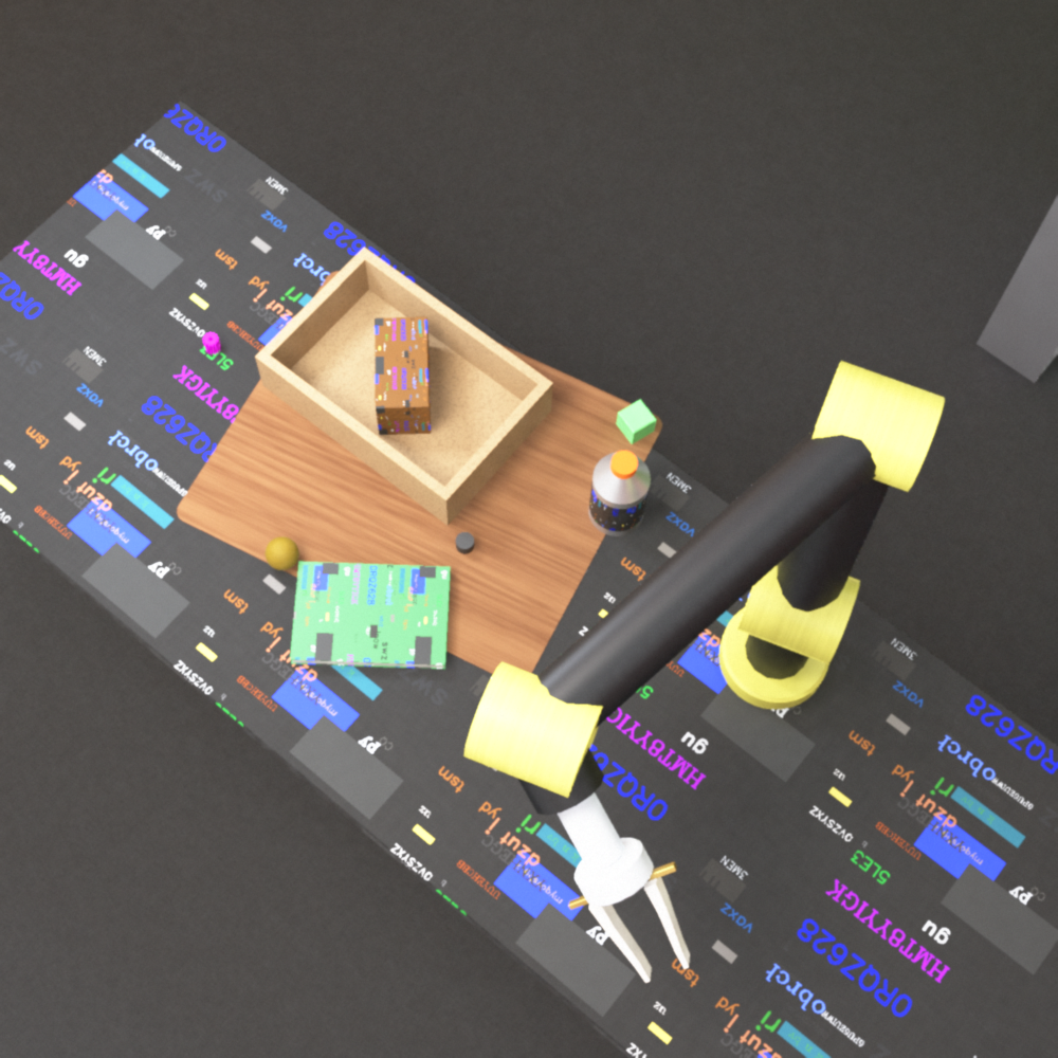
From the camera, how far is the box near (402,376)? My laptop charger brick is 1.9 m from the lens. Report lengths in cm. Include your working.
Actual size ≈ 14.2 cm
Endpoints: (401, 317), (403, 433)
Size in the image = sqrt((403 - 401)^2 + (433 - 317)^2) = 116 px
Focal length ≈ 1650 px
Depth = focal length * actual size / size in the image = 1650 * 14.2 / 116 = 202.0 cm
